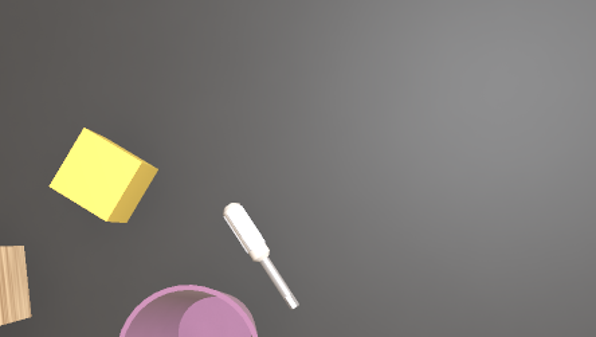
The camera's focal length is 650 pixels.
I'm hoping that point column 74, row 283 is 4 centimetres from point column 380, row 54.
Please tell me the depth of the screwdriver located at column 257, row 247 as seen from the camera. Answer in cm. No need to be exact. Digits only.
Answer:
46
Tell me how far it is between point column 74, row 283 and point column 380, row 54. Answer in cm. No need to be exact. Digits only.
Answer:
28
